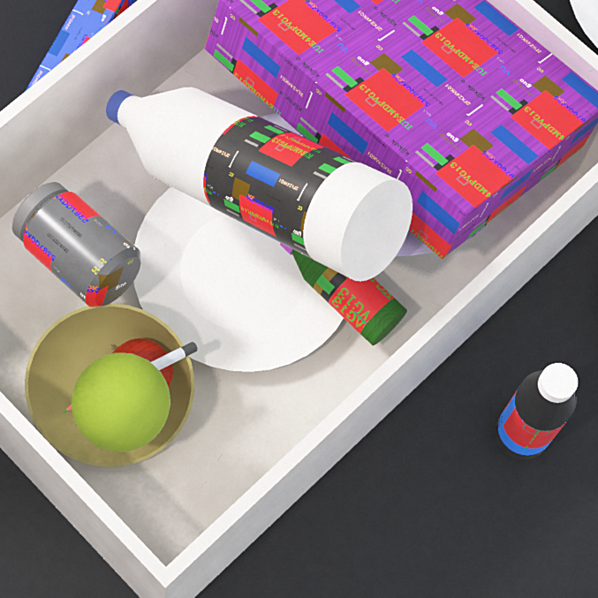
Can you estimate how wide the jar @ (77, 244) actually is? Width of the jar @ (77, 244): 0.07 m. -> 0.07 m
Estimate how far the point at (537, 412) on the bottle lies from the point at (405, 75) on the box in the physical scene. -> 0.34 m
